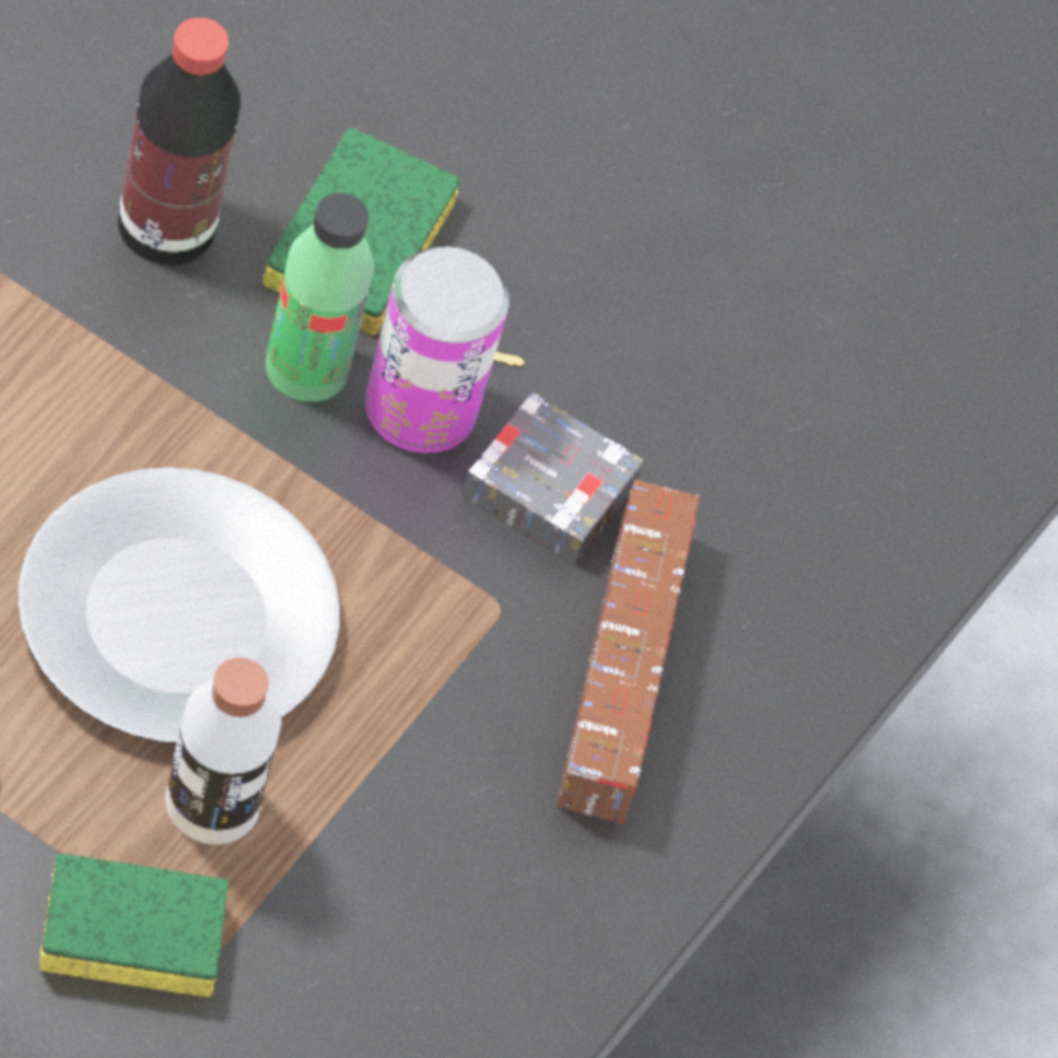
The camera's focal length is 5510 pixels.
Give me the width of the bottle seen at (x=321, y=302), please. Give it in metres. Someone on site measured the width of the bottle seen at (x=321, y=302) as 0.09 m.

0.09 m wide.

